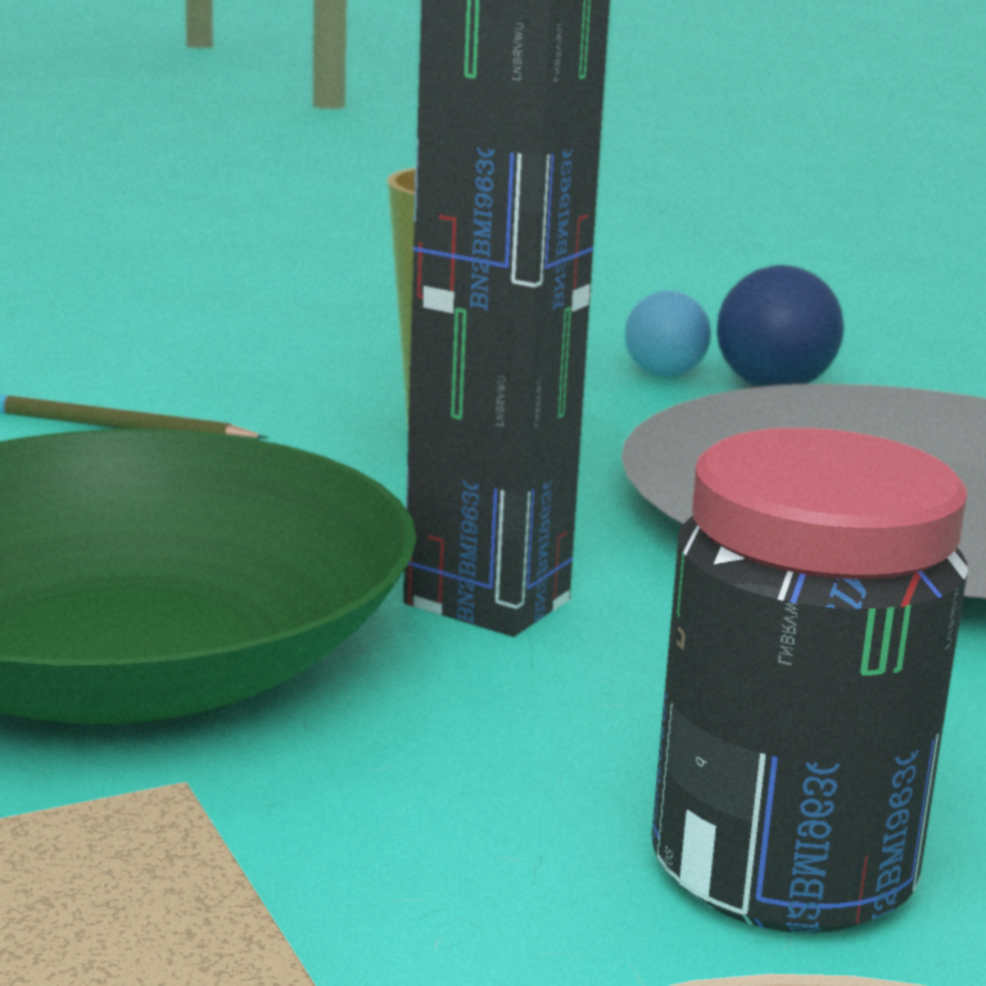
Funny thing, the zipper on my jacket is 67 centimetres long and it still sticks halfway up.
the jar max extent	11.9 centimetres
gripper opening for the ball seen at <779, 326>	5.5 centimetres
